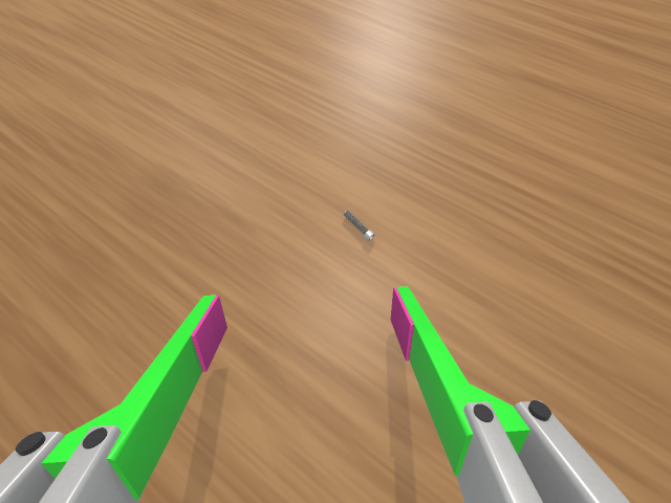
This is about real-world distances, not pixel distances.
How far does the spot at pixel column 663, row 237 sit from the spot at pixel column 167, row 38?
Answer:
Approx. 36.1 cm
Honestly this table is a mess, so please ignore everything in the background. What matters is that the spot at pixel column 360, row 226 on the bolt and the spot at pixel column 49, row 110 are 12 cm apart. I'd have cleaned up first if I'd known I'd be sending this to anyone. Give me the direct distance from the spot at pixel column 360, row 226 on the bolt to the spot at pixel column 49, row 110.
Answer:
12 cm
